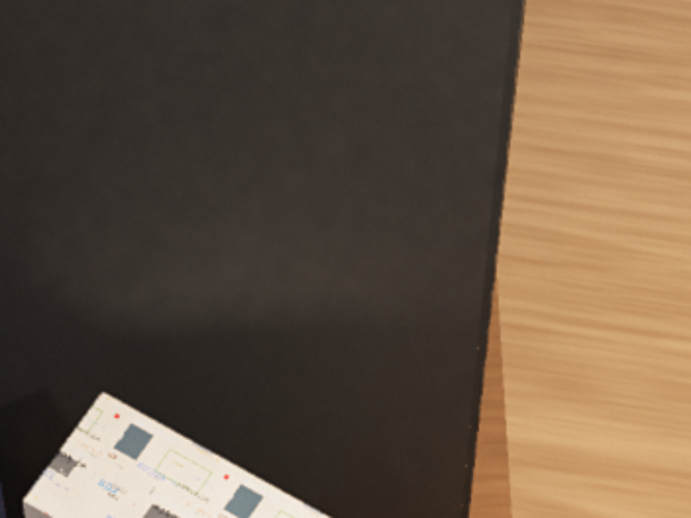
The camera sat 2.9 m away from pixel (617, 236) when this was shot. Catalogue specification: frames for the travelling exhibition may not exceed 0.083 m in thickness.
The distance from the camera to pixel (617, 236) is 2.9 m.
